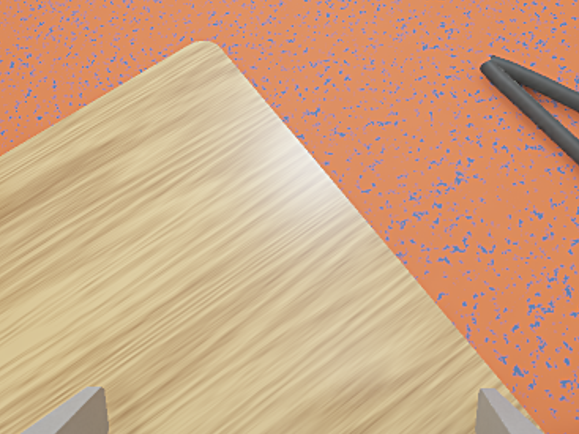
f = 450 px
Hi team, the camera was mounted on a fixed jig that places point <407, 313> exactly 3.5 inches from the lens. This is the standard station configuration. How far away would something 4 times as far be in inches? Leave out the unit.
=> 14
